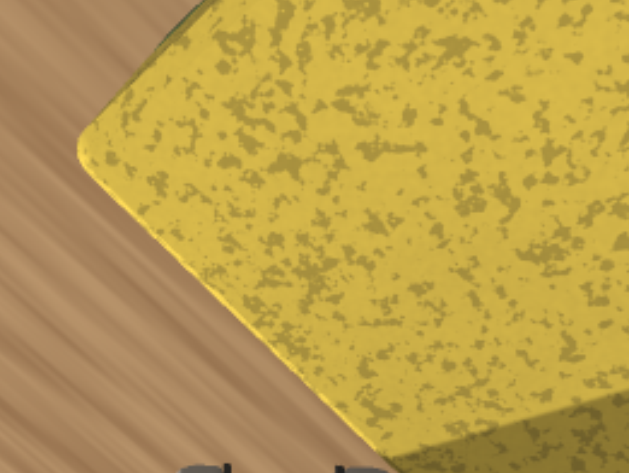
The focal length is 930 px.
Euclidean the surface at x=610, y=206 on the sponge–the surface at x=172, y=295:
0.064 m
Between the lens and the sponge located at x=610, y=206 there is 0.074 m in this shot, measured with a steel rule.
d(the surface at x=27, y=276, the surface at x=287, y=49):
0.068 m
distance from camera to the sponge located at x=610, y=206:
0.074 m
